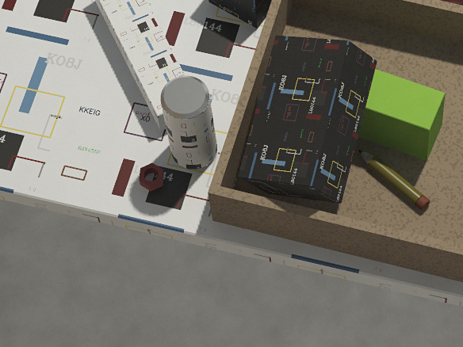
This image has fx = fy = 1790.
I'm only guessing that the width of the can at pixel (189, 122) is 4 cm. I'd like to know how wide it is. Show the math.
Depth ≈ 194.8 cm
Opposite edges: (165, 126), (212, 118)
Size in pixels = √((212 − 165)² + (126 − 118)²) = 48 px
Real size = depth × size in pixels ÷ focal length = 194.8 × 48 ÷ 1790 = 5.2 cm
